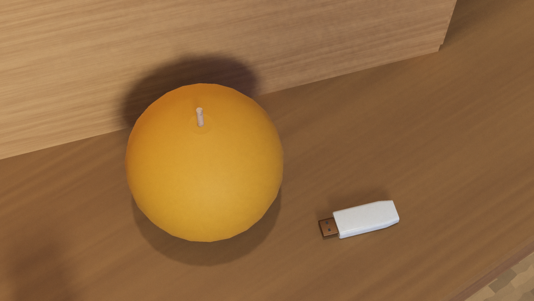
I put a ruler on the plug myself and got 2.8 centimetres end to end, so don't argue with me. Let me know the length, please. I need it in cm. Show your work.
True span = 2.8 cm, as given
No estimate is needed, so the answer is 2.8 cm.
